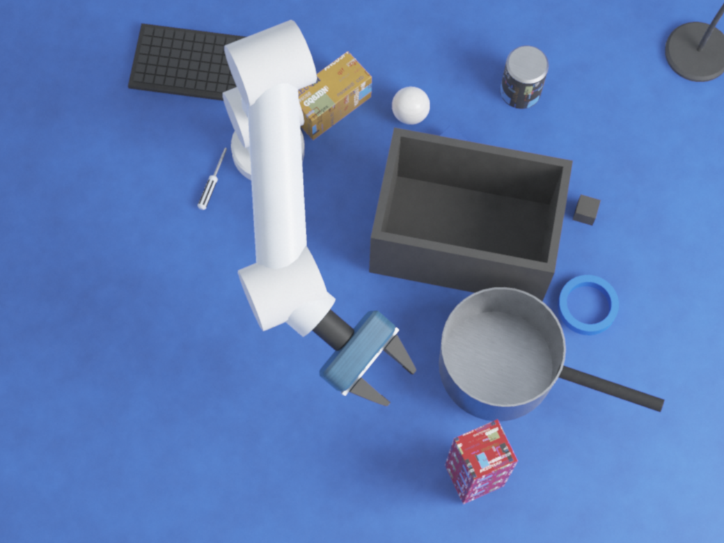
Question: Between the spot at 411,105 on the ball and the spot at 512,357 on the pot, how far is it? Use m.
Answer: 0.48 metres

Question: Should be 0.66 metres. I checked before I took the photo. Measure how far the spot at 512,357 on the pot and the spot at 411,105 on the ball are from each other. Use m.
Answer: 0.66 metres

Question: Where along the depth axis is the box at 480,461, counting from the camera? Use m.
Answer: 2.96 metres

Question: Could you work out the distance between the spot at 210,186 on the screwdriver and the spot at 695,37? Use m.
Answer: 1.28 metres

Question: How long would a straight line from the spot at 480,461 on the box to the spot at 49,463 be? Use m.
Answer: 1 metre

